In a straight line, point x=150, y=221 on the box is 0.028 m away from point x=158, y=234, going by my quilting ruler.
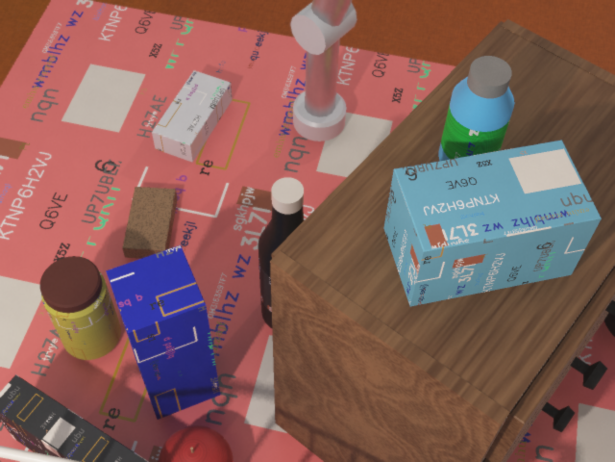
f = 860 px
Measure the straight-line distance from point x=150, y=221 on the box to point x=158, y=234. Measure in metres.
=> 0.028 m.
